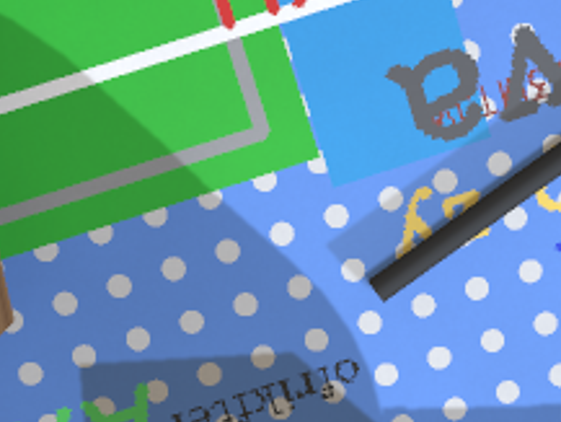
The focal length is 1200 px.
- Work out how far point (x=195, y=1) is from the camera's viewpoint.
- 18.5 cm.
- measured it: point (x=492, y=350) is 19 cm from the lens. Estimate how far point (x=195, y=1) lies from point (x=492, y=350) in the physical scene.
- 7.2 cm.
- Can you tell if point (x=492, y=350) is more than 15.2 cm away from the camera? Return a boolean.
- True
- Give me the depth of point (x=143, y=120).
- 18.5 cm.
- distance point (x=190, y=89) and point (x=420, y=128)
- 3.6 cm.
